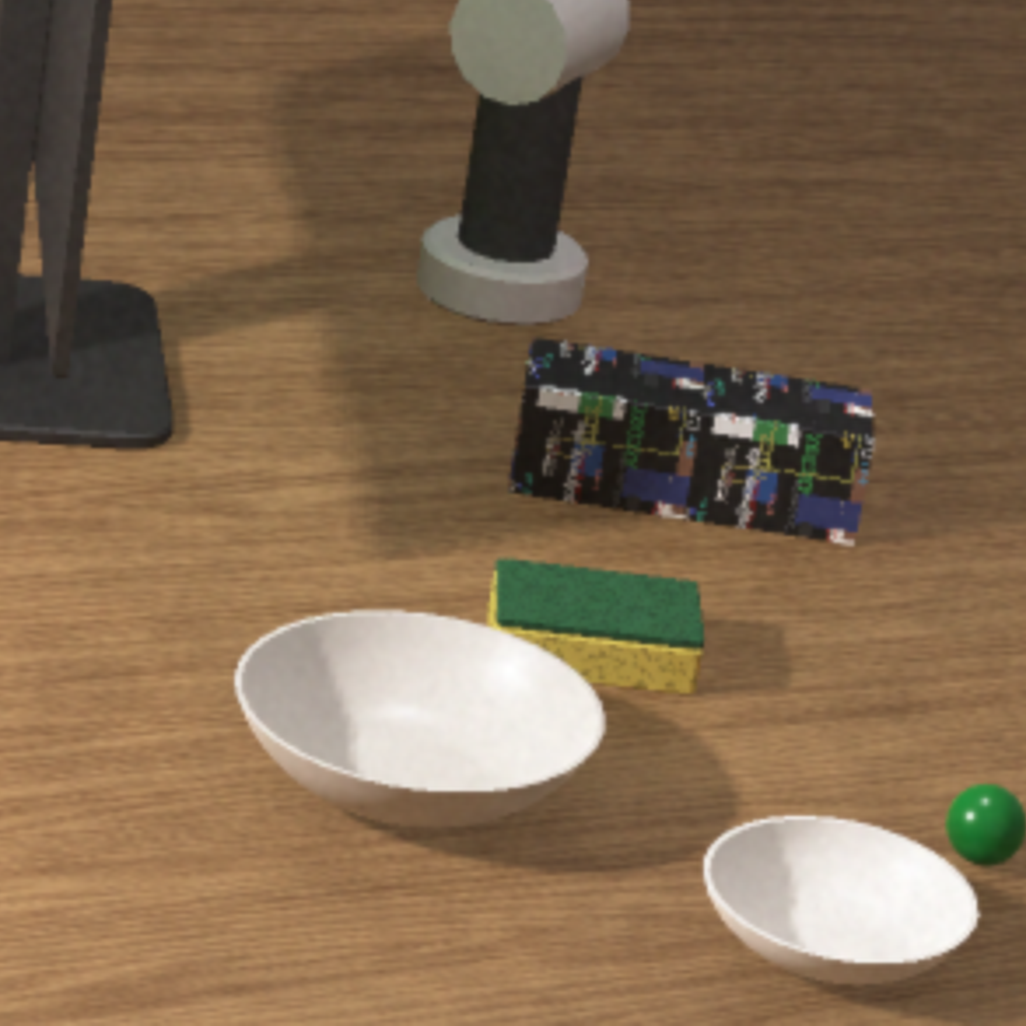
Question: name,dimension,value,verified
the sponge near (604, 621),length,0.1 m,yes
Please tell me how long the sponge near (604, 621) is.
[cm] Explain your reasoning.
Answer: True size = 10.0 cm (your figure)
So the length is 10.0 cm.
